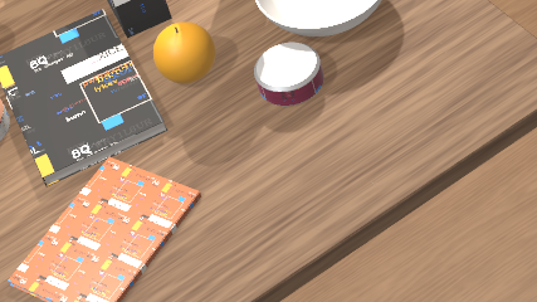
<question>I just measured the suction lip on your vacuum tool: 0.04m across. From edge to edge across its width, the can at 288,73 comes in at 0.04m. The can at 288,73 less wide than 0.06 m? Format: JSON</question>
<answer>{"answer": true}</answer>
